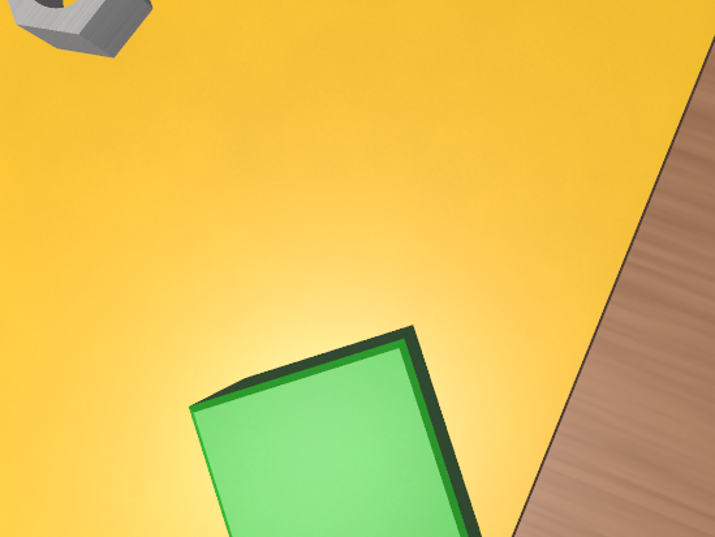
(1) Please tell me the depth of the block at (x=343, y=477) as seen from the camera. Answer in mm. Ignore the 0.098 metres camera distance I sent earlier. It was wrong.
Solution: 121 millimetres
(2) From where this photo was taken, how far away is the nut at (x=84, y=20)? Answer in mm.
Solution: 158 millimetres
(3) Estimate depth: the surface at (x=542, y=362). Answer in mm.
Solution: 155 millimetres
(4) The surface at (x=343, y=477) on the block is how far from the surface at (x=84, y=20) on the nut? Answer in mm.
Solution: 136 millimetres
